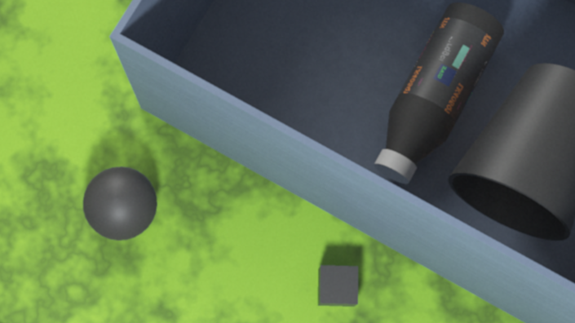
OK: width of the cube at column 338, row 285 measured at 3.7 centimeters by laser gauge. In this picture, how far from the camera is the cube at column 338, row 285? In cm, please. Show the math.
Actual size ≈ 3.7 cm, as given
Opposite edges: (318, 285), (358, 286)
Size in pixels = sqrt((358 - 318)^2 + (286 - 285)^2) = 40 px
Focal length ≈ 940 px
Depth = focal length * actual size / size in pixels = 940 * 3.7 / 40 = 87.0 cm
